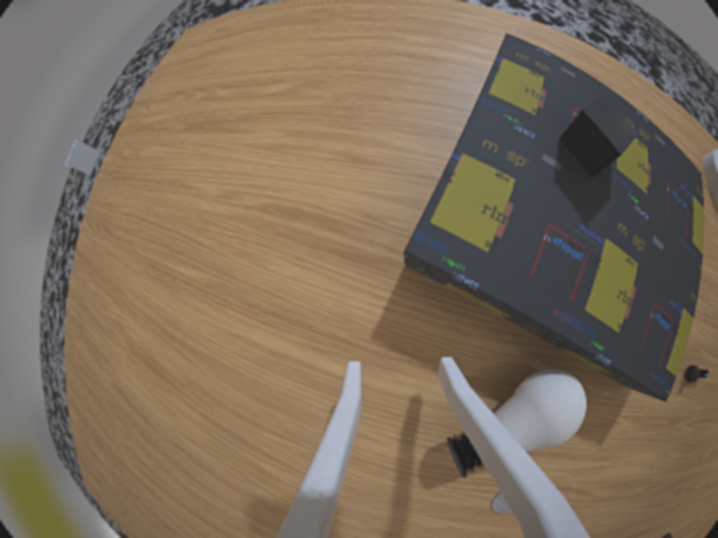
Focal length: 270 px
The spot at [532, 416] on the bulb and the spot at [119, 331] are 12.6in apart.
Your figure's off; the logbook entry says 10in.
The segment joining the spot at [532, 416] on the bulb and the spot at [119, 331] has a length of 10in.
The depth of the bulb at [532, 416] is 2.9in.
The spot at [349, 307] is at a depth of 4.6in.
